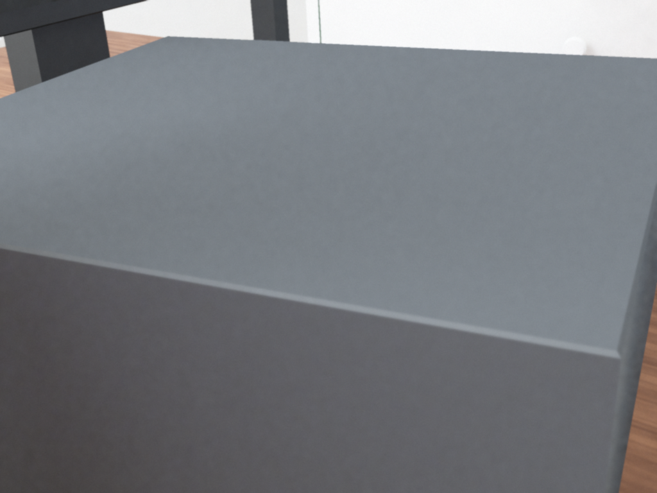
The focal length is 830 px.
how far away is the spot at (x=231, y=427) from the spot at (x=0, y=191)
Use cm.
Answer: 8.8
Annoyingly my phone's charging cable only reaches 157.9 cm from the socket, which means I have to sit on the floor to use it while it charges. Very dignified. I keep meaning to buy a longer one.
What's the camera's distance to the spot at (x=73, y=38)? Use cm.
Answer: 48.9
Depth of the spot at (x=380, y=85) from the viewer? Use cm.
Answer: 28.4
